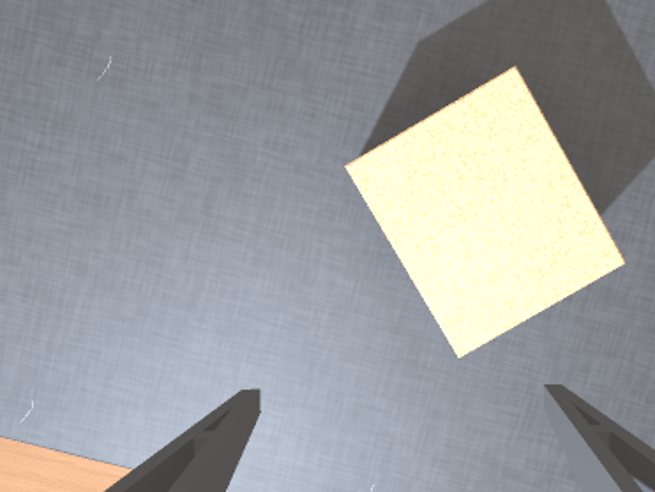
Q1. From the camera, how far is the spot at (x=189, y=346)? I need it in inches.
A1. The spot at (x=189, y=346) has a depth from the camera of 14.3 in.

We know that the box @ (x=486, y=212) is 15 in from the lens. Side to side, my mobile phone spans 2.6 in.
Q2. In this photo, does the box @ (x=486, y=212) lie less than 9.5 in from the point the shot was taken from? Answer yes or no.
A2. no

